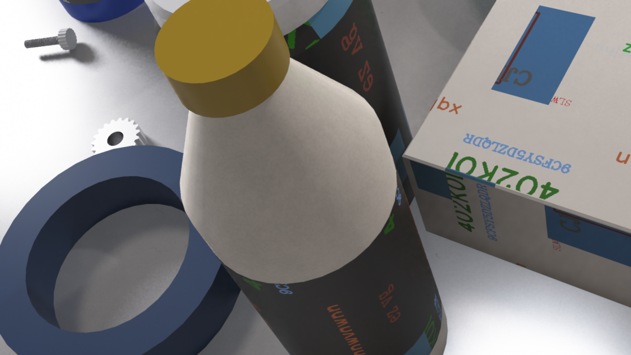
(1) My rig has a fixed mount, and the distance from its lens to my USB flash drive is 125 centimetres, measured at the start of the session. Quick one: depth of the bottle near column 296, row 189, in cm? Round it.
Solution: 22
